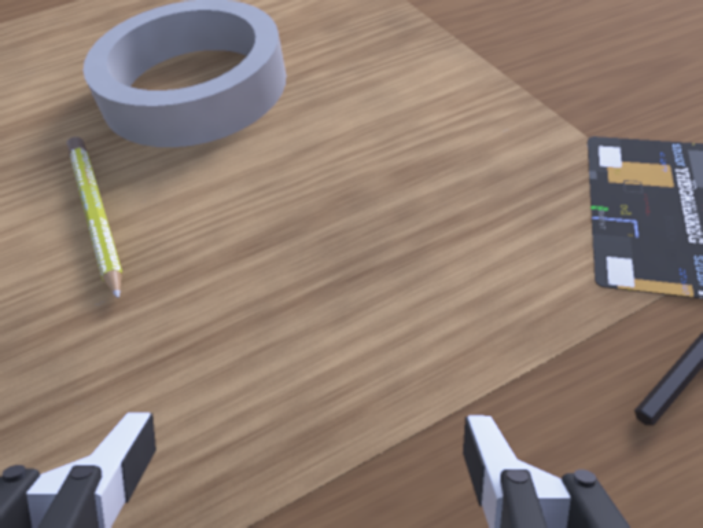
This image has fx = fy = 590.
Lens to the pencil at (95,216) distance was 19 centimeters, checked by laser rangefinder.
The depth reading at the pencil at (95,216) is 19 centimeters.
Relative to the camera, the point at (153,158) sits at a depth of 22 centimeters.
